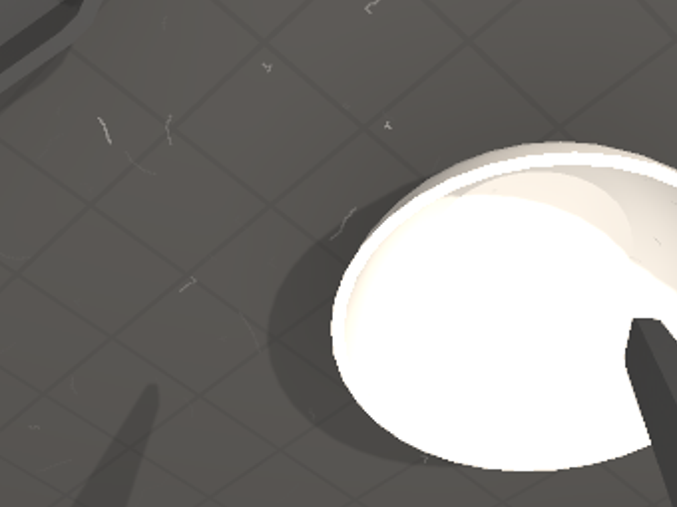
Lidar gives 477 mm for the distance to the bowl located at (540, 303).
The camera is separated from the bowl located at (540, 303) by 477 mm.
